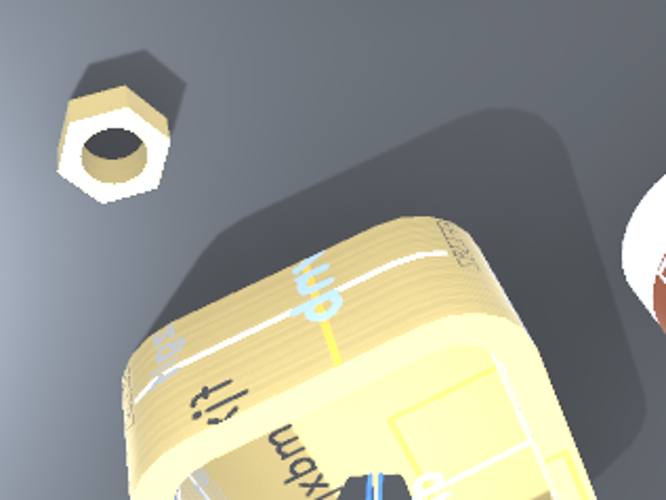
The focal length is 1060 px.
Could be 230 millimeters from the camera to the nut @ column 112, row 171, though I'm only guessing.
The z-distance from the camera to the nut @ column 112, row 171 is 186 millimeters.
